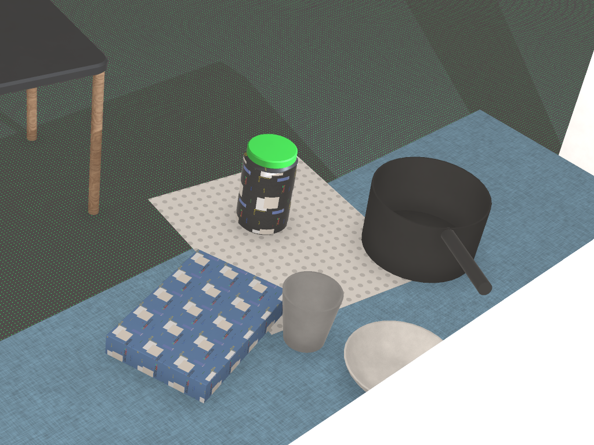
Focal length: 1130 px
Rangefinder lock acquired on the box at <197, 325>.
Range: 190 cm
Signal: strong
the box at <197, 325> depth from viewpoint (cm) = 190
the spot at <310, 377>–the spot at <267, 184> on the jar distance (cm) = 40
